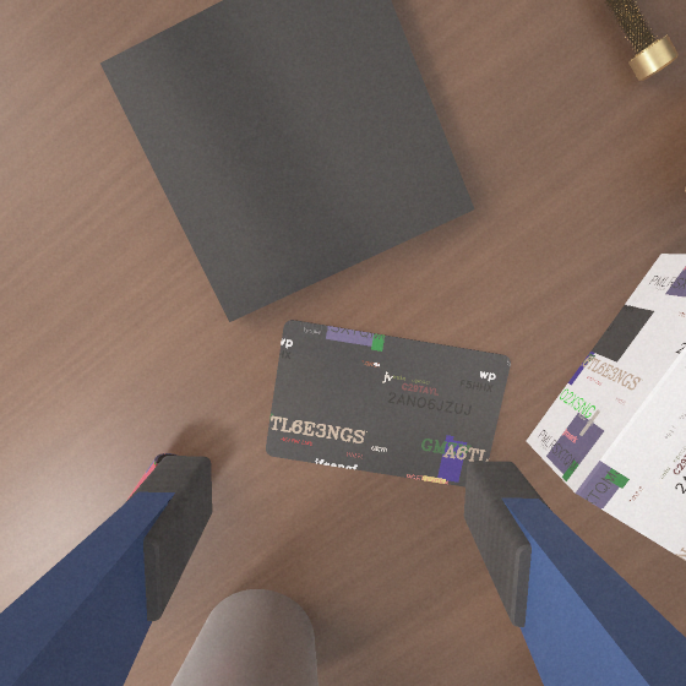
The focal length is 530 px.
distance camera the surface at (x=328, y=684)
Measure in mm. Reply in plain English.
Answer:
Relative to the camera, the surface at (x=328, y=684) sits at a depth of 223 mm.
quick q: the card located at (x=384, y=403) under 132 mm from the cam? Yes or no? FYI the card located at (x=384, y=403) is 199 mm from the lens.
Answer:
No.
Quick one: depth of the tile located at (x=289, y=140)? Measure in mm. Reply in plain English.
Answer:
The tile located at (x=289, y=140) sits 177 mm from the camera.
